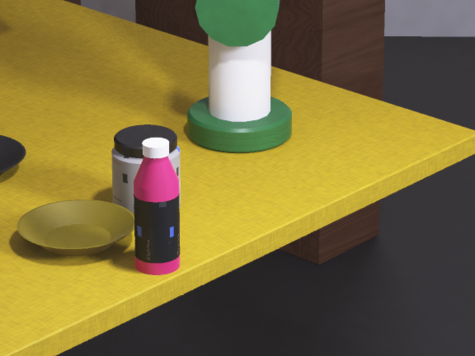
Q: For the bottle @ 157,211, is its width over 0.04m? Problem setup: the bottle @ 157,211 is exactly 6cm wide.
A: yes
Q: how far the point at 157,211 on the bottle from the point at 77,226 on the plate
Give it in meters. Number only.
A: 0.21
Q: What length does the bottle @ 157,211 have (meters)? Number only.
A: 0.19
